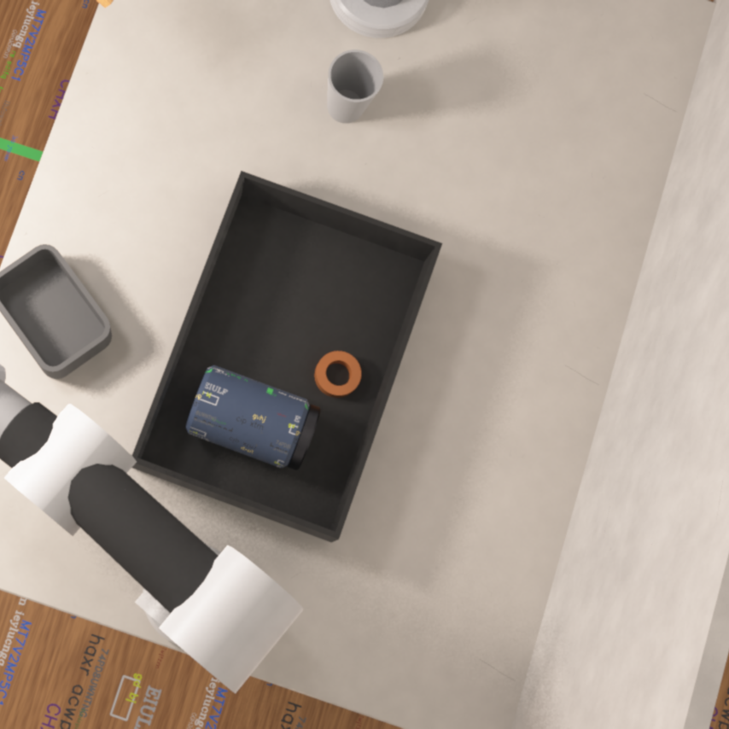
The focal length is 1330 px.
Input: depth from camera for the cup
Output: about 170 cm
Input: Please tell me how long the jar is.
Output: about 14 cm
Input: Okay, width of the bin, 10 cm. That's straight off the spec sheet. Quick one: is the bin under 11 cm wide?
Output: yes
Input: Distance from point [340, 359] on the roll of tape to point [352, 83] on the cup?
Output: about 35 cm
